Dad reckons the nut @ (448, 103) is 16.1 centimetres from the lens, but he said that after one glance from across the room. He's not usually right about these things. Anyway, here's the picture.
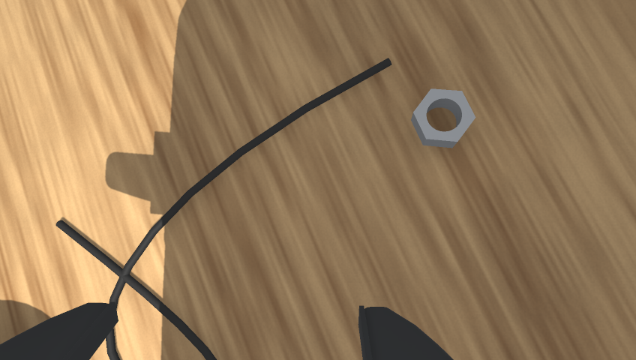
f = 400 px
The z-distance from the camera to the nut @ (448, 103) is 15.1 centimetres.
